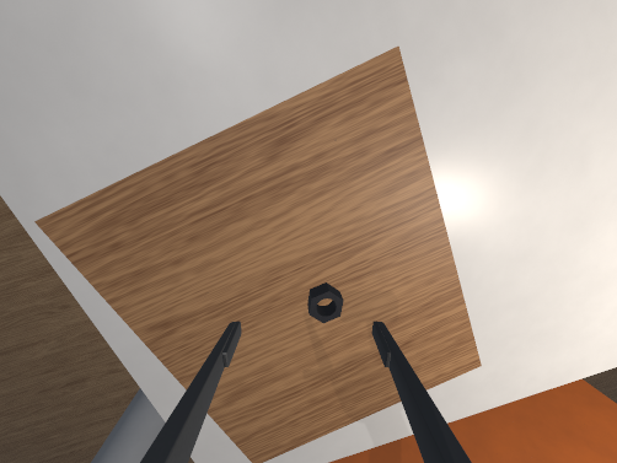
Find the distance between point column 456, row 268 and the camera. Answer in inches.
The depth of point column 456, row 268 is 9.3 inches.
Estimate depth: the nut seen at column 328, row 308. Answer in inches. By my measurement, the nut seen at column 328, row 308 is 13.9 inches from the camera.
The distance from the camera to the nut seen at column 328, row 308 is 13.9 inches.
